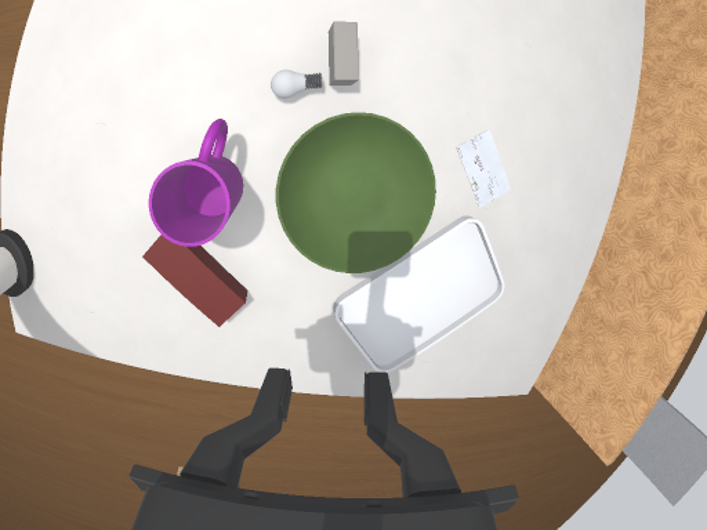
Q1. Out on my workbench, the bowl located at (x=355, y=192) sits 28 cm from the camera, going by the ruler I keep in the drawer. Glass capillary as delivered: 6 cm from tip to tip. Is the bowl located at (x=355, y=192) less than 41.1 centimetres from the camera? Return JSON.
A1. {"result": true}

